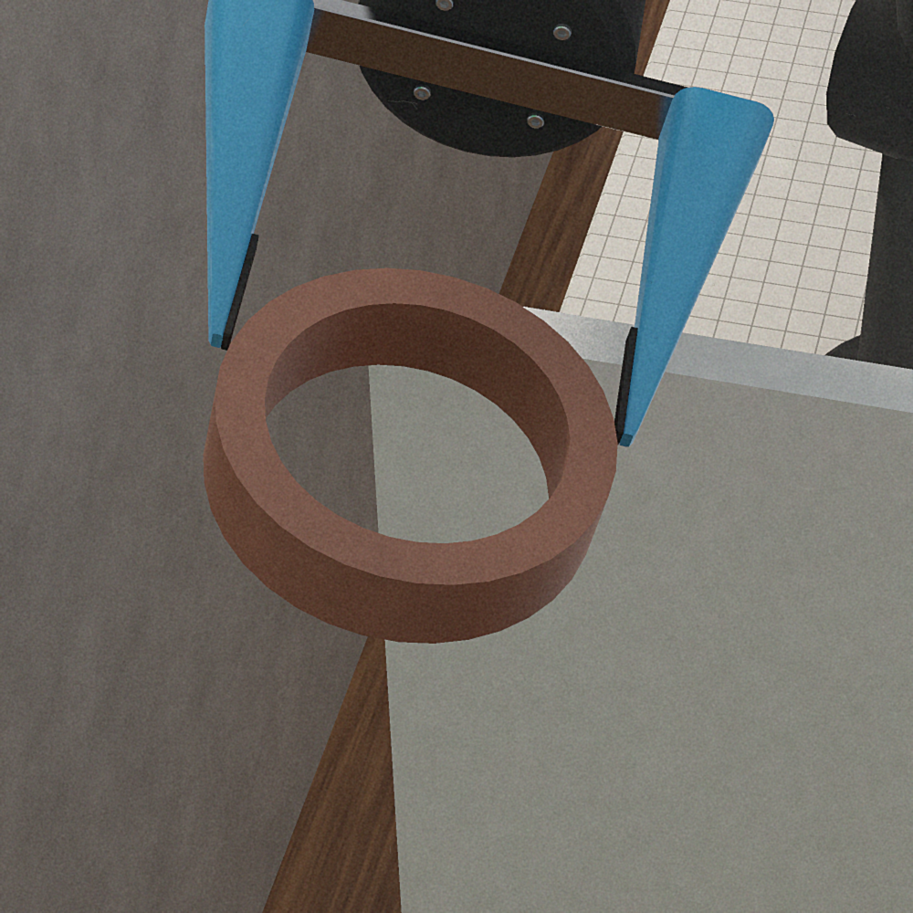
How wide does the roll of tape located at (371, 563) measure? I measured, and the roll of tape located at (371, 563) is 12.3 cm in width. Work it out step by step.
Actual size ≈ 12.3 cm, as given
There's nothing to calculate: the width is 12.3 cm.
